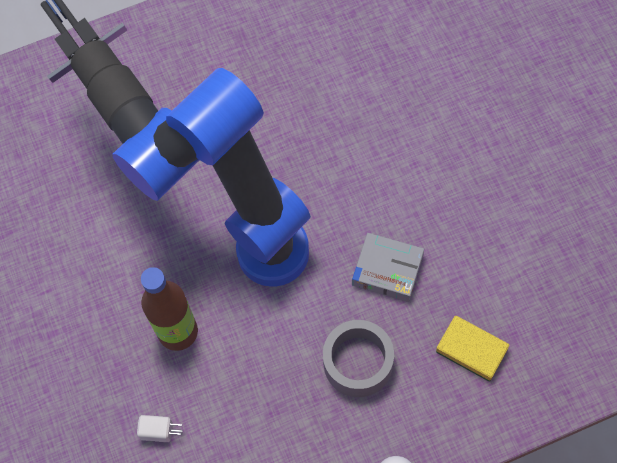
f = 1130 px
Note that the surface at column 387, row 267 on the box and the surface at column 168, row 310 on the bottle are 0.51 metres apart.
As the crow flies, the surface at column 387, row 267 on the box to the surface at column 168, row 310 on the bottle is 0.51 metres.
